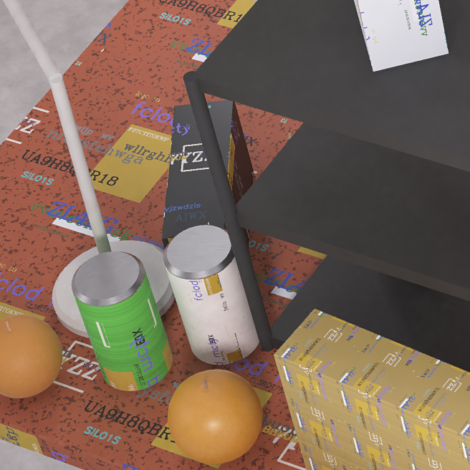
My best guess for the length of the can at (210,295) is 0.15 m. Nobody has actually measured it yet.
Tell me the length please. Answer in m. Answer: 0.13
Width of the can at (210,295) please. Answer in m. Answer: 0.06
